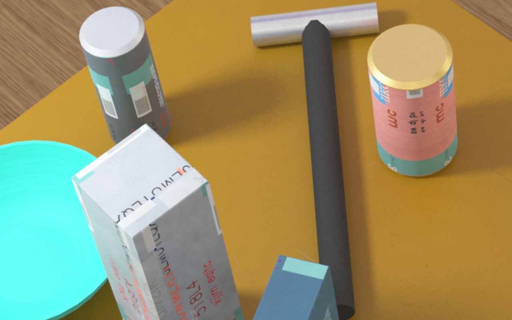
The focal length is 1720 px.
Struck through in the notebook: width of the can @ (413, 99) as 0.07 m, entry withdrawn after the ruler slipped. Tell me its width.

Roughly 0.06 m

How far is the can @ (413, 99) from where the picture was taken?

Roughly 1.32 m

